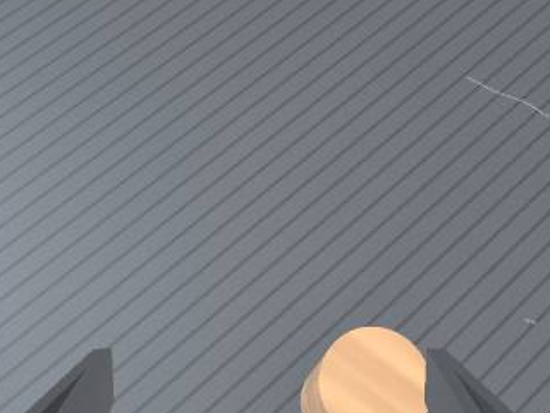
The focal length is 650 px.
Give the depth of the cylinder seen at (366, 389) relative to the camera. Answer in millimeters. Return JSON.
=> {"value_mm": 161}
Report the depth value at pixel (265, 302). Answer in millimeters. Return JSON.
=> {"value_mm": 244}
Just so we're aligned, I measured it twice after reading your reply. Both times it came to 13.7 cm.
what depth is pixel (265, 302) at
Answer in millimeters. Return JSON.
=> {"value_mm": 137}
